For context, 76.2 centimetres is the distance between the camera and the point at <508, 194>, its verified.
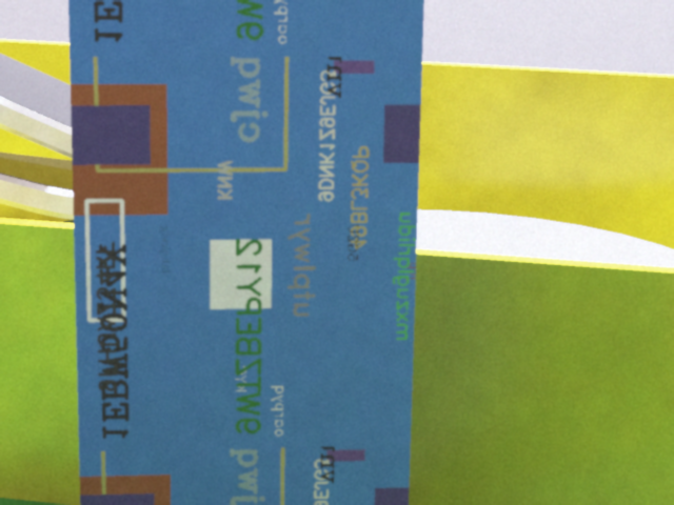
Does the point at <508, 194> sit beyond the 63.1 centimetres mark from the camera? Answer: yes
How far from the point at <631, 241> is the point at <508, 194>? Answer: about 7.6 centimetres
